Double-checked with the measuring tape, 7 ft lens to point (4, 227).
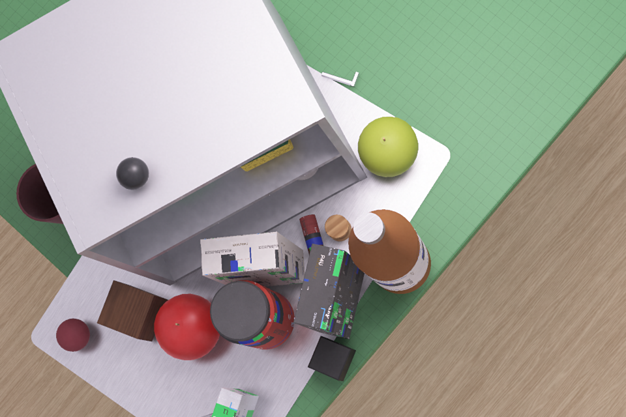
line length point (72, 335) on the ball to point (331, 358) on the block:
1 ft
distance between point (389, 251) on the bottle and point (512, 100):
1 ft
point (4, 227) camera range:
7 ft
